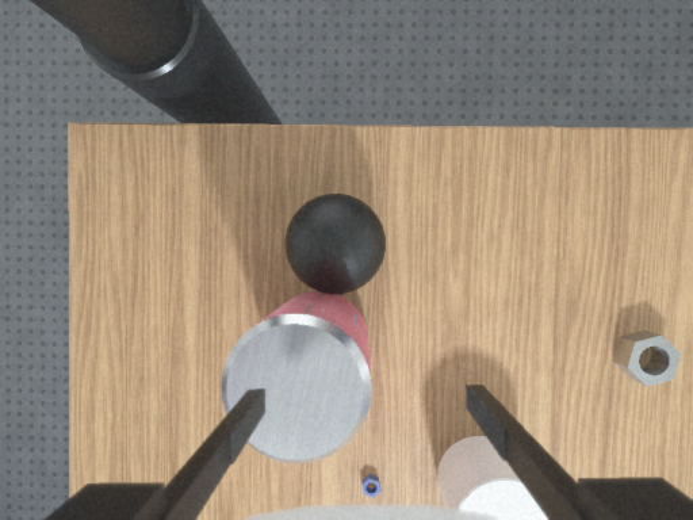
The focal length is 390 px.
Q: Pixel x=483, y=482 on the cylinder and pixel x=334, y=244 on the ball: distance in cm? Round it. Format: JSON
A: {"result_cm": 17}
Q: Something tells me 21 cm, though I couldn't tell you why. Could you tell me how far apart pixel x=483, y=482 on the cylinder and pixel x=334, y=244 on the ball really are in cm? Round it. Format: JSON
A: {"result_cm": 17}
